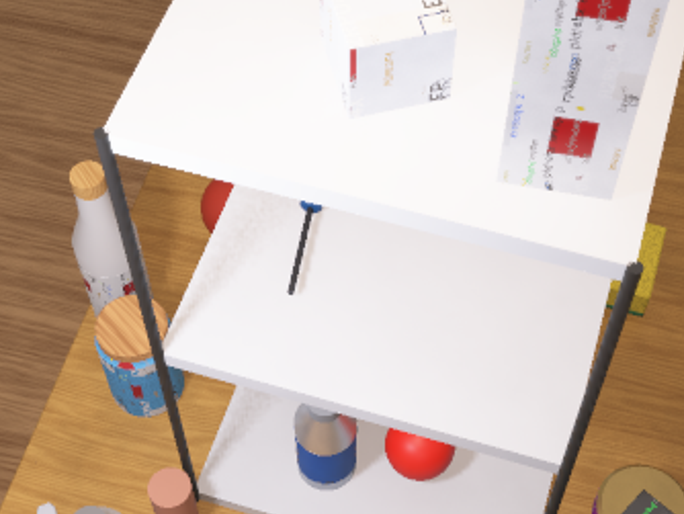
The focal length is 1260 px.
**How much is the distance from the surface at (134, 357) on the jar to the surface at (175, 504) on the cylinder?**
13.6 cm.

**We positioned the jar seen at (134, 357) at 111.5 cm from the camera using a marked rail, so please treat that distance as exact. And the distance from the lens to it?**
111.5 cm.

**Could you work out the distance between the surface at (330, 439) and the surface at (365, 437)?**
11.2 cm.

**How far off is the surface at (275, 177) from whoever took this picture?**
71 cm.

